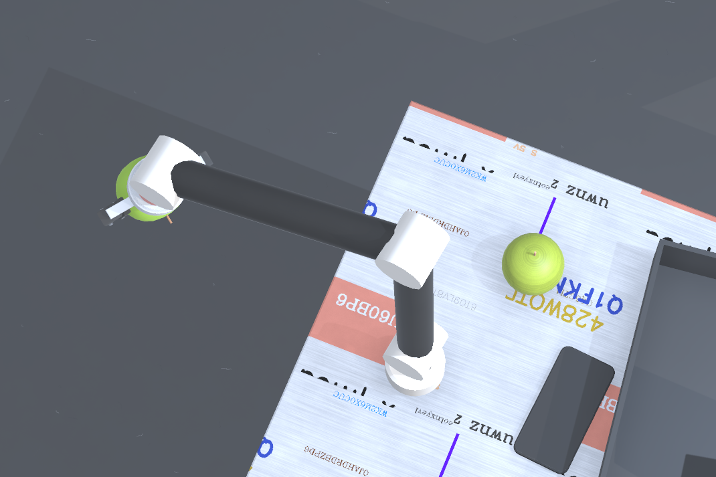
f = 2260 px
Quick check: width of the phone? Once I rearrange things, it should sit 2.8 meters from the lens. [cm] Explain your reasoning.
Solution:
Depth ~ 259.3 cm
Edge pixels: (538, 396), (590, 422)
Span in pixels = sqrt((590 - 538)**2 + (422 - 396)**2) = 58 px
Real span = depth * span in pixels / focal length = 259.3 * 58 / 2260 = 6.7 cm
